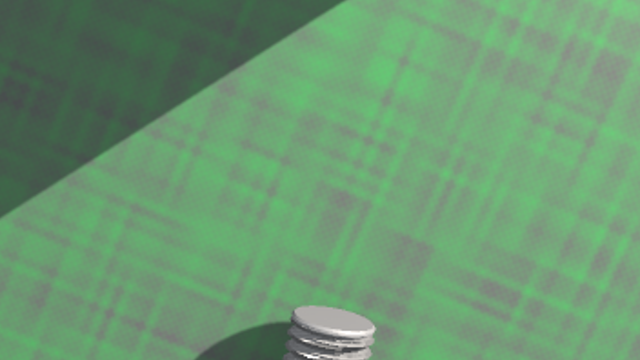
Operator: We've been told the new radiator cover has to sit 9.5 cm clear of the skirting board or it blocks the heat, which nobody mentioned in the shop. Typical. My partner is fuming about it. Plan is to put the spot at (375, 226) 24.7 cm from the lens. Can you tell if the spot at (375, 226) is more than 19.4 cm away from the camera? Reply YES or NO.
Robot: YES.
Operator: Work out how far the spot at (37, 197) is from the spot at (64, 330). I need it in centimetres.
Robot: 4.3
